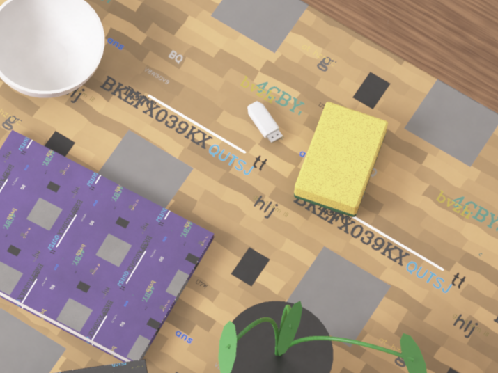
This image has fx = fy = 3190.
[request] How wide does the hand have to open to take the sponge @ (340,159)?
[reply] 0.07 meters
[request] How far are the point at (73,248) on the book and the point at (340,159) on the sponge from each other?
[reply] 0.29 meters
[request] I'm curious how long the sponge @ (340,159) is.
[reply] 0.11 meters
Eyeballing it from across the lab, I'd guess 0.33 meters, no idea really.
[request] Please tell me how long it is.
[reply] 0.11 meters
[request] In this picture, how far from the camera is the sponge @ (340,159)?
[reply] 3.25 meters
